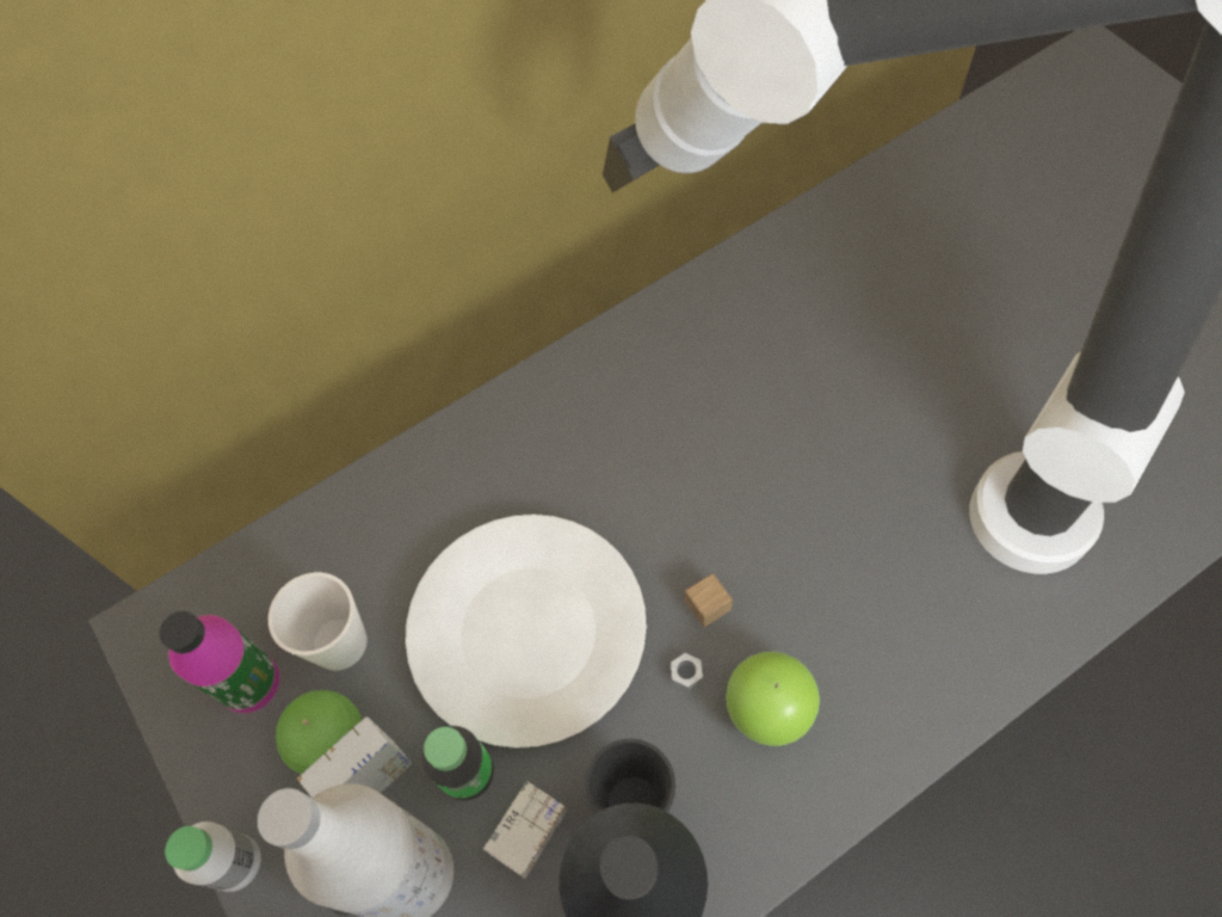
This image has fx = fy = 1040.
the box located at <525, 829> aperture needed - 0.04 meters
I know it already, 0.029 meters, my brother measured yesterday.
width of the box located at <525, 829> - 0.029 meters
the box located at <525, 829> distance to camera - 0.604 meters
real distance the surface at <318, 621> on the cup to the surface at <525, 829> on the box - 0.192 meters
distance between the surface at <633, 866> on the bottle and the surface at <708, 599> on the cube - 0.275 meters
